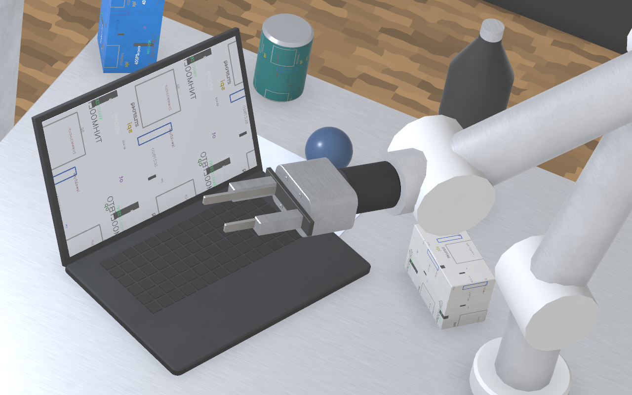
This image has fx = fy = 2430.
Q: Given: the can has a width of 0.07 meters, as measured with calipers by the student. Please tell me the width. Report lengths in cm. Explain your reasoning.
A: Real size: about 7.0 cm (given)
Answer: 7.0 cm
